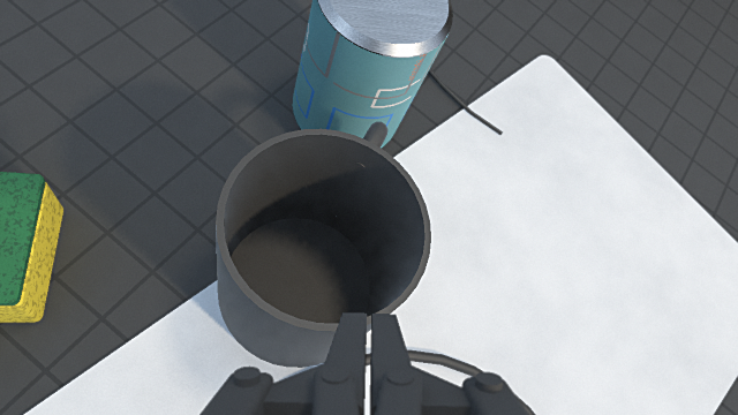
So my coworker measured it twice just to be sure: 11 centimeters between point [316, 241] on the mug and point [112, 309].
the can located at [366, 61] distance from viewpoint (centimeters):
25.4
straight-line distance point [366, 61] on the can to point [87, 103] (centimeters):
17.2
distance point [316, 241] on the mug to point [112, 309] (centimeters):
11
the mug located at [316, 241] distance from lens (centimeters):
30.4
